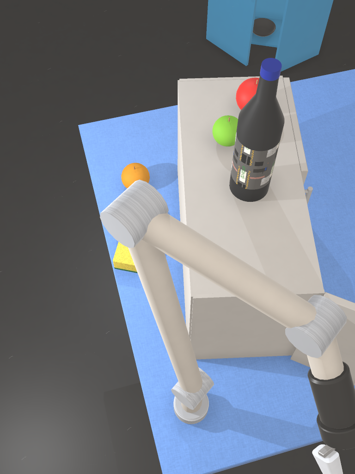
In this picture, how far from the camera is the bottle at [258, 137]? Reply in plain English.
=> Relative to the camera, the bottle at [258, 137] sits at a depth of 90.8 cm.
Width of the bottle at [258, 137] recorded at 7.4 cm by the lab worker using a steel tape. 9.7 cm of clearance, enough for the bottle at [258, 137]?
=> Yep
